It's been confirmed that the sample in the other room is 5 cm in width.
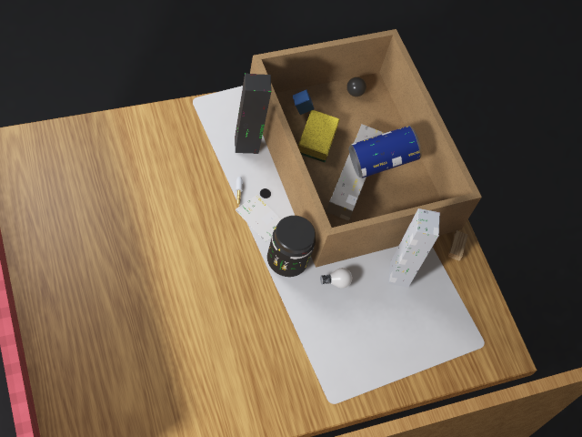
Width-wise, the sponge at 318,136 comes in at 6 cm.
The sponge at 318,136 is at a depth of 177 cm.
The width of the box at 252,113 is 5 cm.
